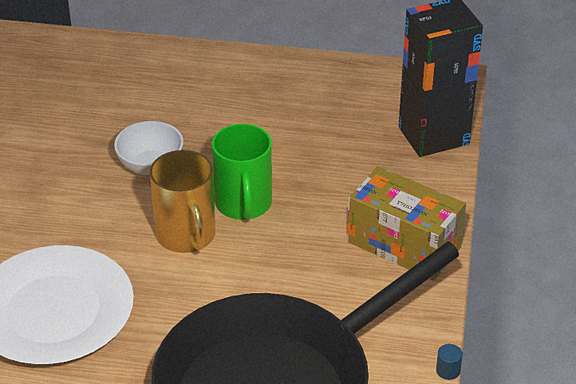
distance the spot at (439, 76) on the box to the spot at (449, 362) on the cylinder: 0.41 metres
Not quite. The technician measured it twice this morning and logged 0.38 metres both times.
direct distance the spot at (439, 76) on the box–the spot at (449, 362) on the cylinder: 0.38 metres
